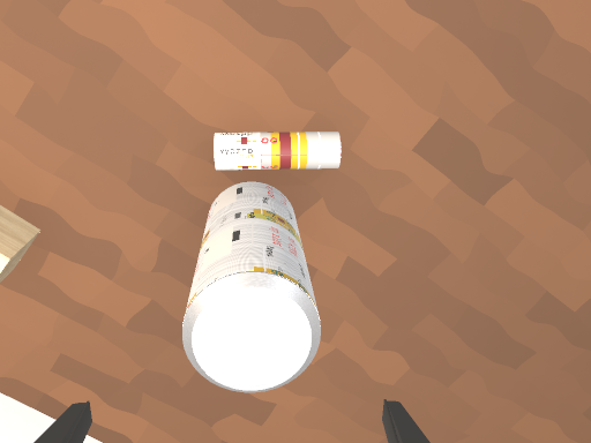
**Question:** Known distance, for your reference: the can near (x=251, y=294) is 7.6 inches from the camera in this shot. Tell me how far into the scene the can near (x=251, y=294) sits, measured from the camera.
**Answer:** Along the camera's viewing axis, the can near (x=251, y=294) is 7.6 inches out.

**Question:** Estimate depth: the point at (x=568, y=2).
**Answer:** Measured from the camera, the point at (x=568, y=2) is 11.7 inches away.

